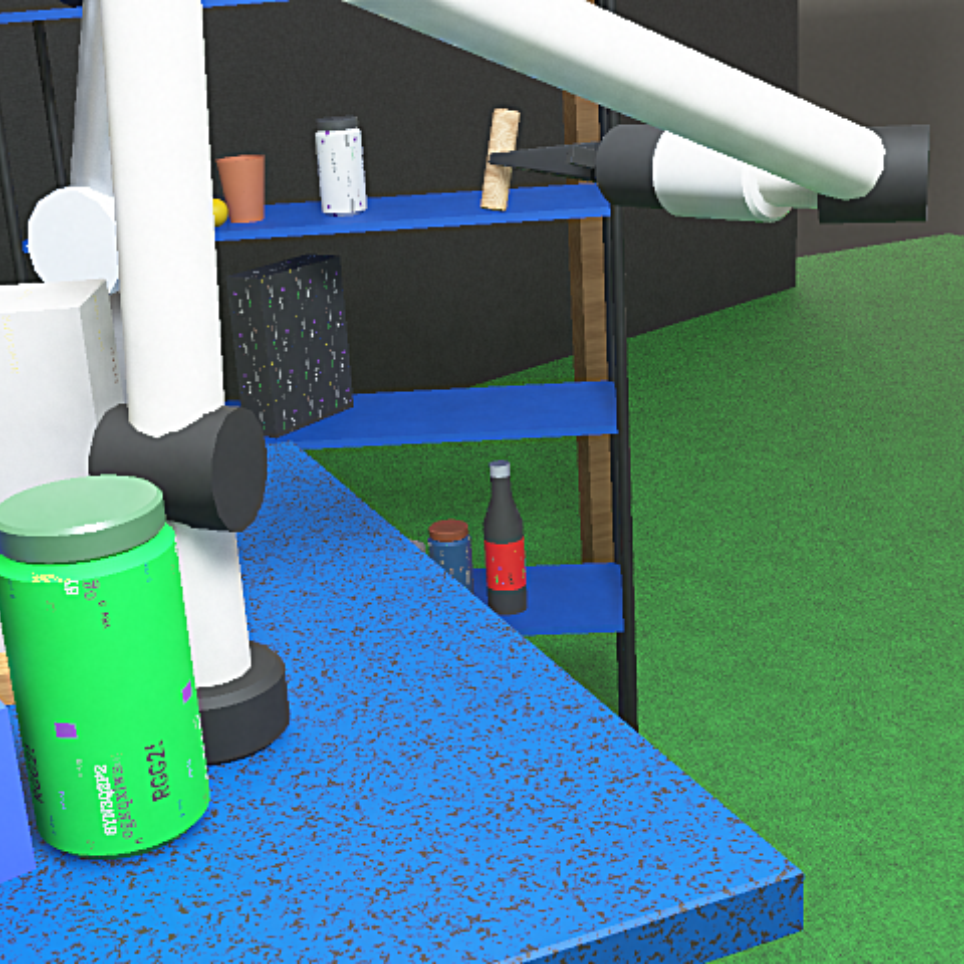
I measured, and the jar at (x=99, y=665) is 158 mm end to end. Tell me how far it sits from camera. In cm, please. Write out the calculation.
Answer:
True size: about 15.8 cm (your figure)
Edge pixels: (70, 478), (133, 855)
Apparent size = sqrt((133 - 70)^2 + (855 - 478)^2) = 382 px
Focal length: about 1480 px
Depth = focal length * true size / apparent size = 1480 * 15.8 / 382 = 61.2 cm
